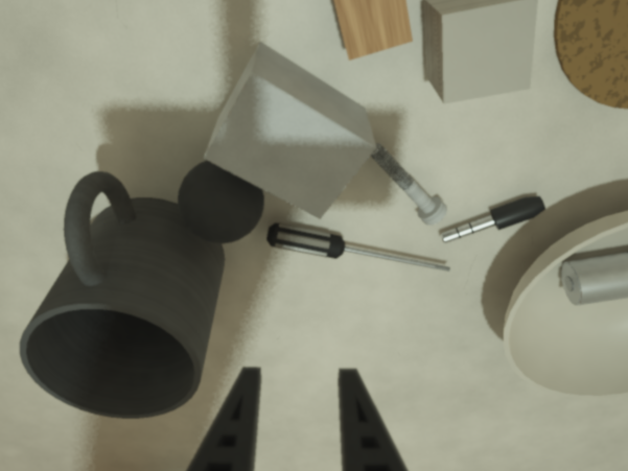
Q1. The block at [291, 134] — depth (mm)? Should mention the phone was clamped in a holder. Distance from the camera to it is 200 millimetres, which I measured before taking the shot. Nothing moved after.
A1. 200 millimetres

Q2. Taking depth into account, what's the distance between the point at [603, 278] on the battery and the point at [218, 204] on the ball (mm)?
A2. 219 millimetres

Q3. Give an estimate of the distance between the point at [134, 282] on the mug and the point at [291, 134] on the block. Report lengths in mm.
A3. 97 millimetres

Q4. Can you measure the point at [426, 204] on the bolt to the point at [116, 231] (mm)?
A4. 164 millimetres

